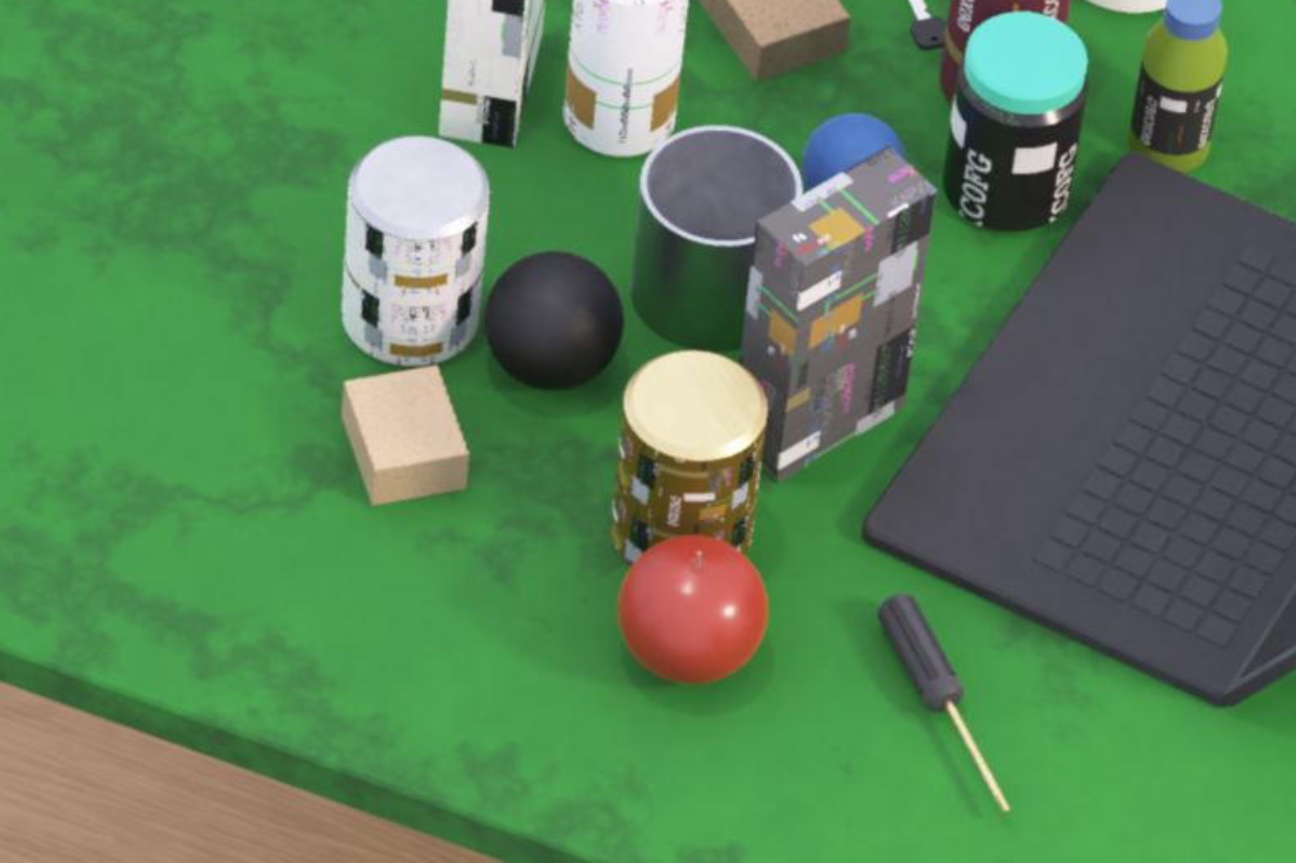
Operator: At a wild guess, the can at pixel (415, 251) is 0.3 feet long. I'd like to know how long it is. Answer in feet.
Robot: 0.4 feet.
